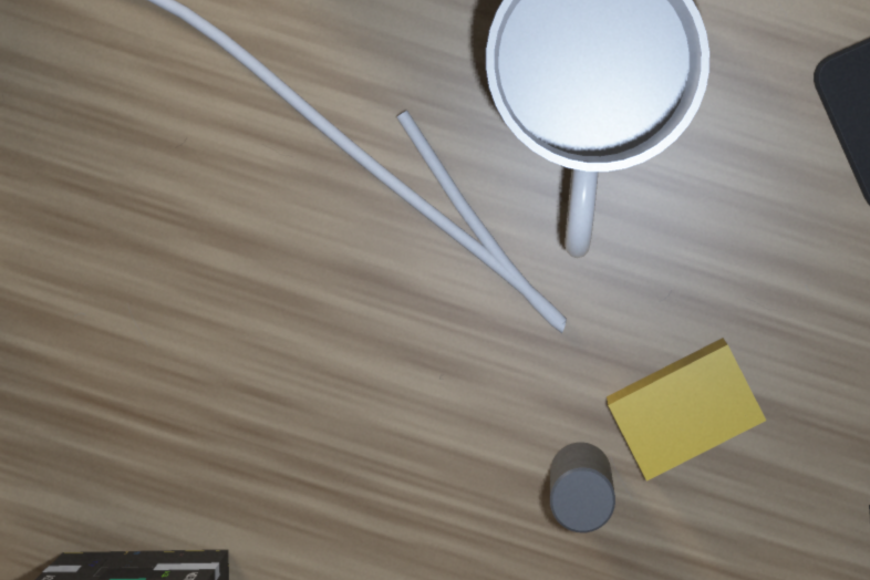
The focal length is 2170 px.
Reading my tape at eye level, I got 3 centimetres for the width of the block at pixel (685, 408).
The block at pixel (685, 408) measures 3 centimetres across.
